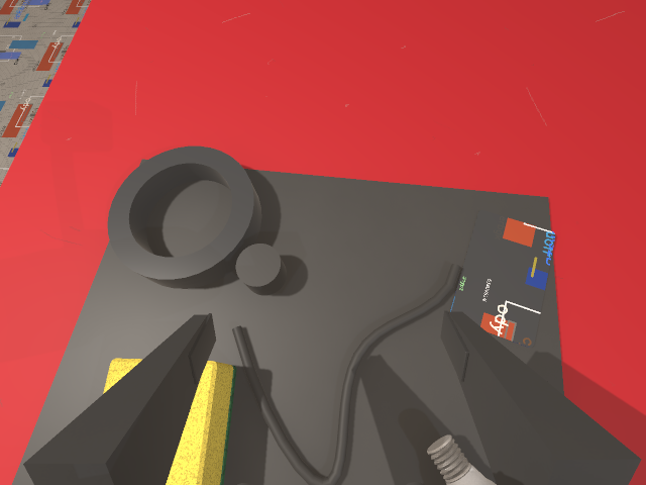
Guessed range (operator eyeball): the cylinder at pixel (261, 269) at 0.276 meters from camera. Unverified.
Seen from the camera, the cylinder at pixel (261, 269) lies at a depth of 0.239 meters.
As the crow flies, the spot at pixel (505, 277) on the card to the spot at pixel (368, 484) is 0.157 meters.
